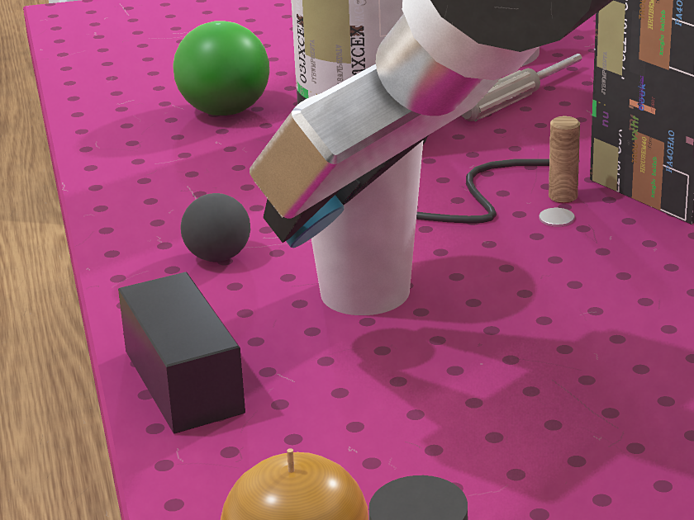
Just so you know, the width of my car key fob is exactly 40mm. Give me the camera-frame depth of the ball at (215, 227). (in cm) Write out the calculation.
Real size ≈ 3.8 cm
Edges: (181, 227), (249, 227)
Apparent size = 249 - 181 = 68 px
Focal length ≈ 1480 px
Depth = focal length × real size / apparent size = 1480 × 3.8 / 68 = 82.7 cm
